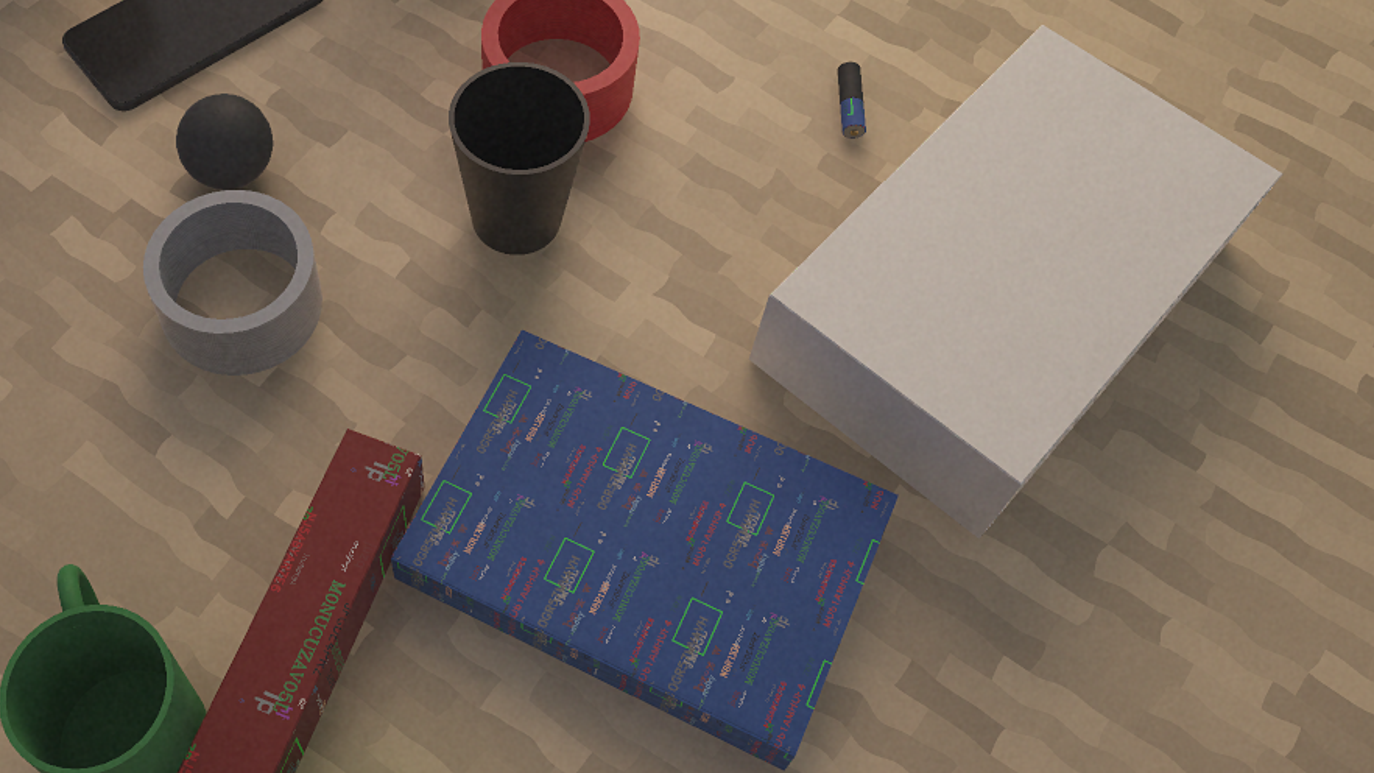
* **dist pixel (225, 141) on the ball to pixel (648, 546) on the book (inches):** 13.1
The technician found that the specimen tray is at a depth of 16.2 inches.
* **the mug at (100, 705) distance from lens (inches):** 28.2
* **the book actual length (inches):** 8.5
